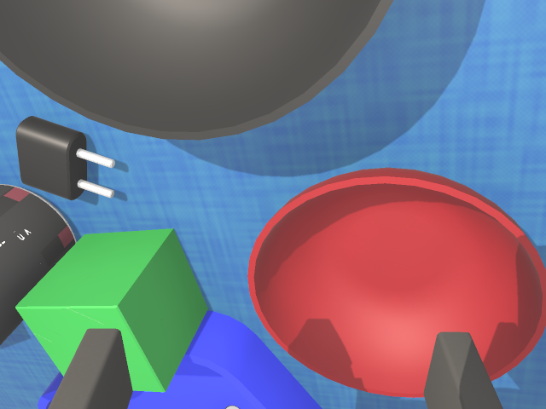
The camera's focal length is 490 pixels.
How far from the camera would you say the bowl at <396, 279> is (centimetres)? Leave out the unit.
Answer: 24.6
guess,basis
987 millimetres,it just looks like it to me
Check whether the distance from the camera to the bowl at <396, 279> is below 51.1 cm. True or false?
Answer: True
